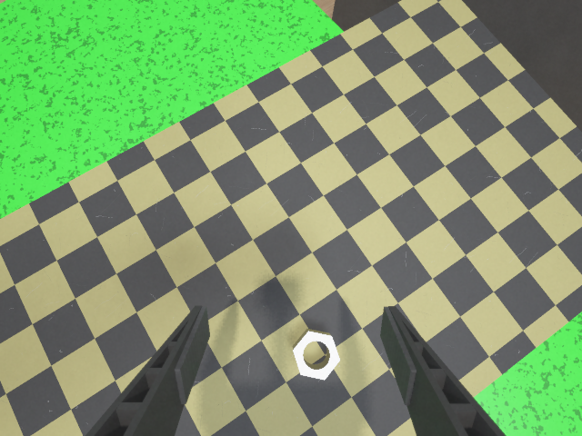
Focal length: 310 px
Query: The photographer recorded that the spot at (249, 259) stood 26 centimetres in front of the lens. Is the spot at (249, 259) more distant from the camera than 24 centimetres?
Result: Yep
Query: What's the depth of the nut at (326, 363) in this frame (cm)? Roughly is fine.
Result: The camera sees the nut at (326, 363) at a depth of 23 centimetres.
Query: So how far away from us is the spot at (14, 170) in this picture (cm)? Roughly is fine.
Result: The range from the camera to the spot at (14, 170) is 27 centimetres.
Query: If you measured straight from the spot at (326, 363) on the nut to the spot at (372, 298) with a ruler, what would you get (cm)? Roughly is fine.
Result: The Euclidean distance from the spot at (326, 363) on the nut to the spot at (372, 298) measures 6 centimetres.
